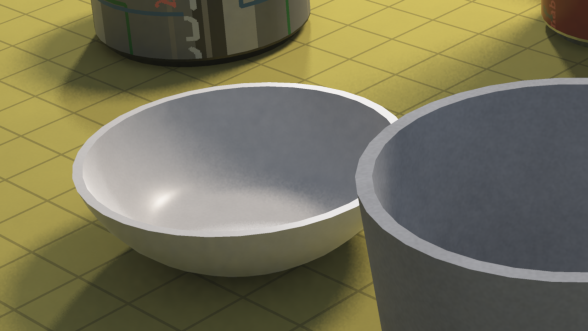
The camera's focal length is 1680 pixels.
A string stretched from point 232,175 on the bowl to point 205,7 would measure 10.1 centimetres.
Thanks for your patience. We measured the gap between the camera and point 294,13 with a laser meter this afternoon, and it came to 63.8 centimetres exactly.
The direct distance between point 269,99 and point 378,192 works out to 24 centimetres.
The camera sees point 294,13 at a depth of 63.8 centimetres.
